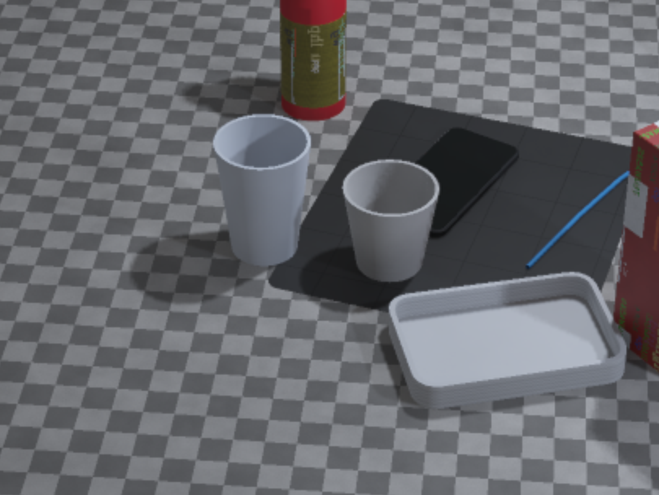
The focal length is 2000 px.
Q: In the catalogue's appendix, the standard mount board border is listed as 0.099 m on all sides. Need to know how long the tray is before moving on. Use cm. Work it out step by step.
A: Depth ≈ 160.1 cm
Endpoints: (397, 355), (615, 324)
Size in pixels = √((615 − 397)² + (355 − 324)²) = 220 px
True size = depth × size in pixels / focal length = 160.1 × 220 / 2000 = 17.6 cm
